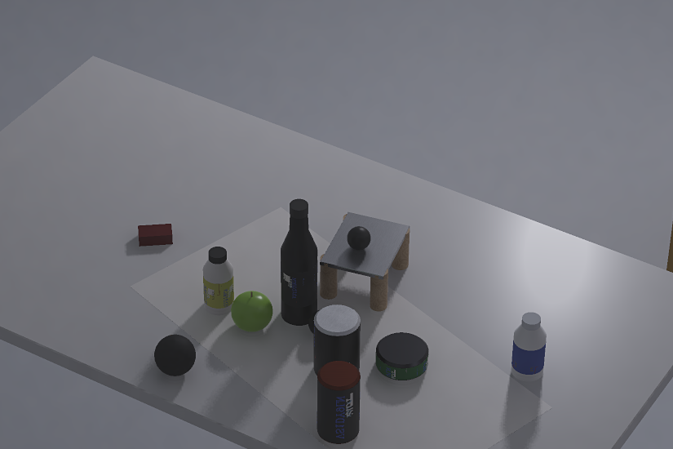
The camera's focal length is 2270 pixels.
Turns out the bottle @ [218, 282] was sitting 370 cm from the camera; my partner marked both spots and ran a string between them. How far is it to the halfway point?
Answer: That would be 185 cm.
